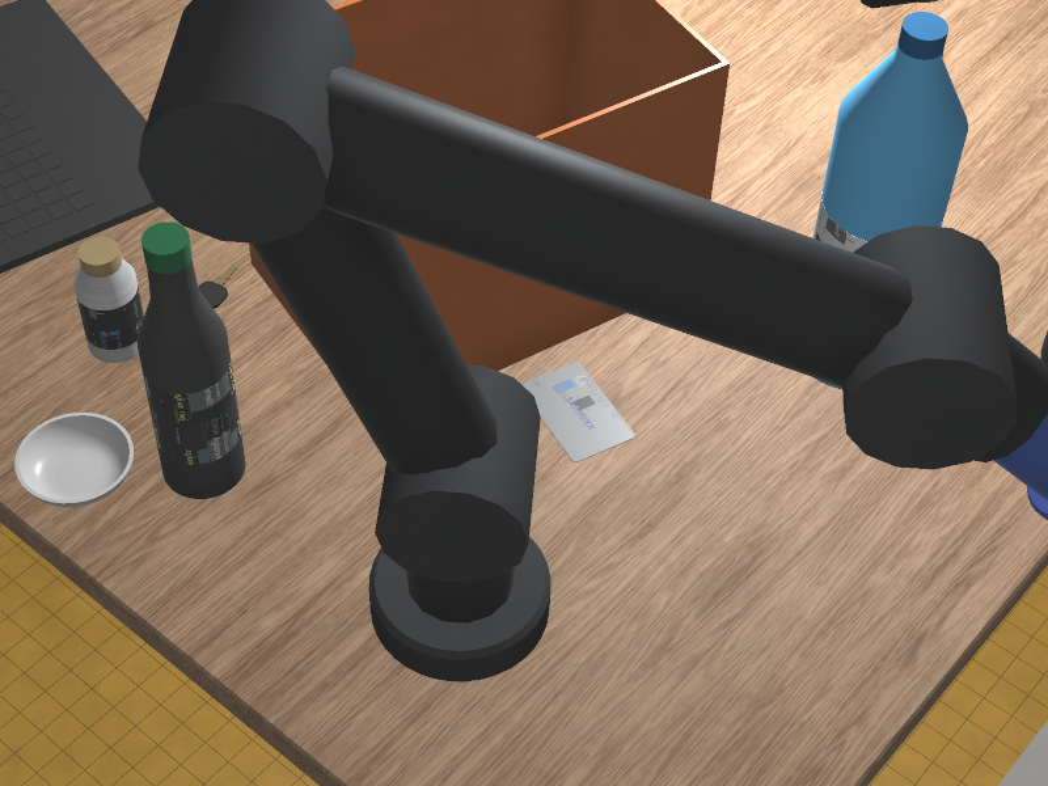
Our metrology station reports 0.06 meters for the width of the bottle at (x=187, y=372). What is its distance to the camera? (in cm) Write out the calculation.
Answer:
Physical size = 6.0 cm (your figure)
Edges: (141, 368), (228, 352)
Size in the image = sqrt((228 - 141)^2 + (368 - 352)^2) = 88 px
Focal length: about 1820 px
Distance = focal length * physical size / size in the image = 1820 * 6.0 / 88 = 124.1 cm
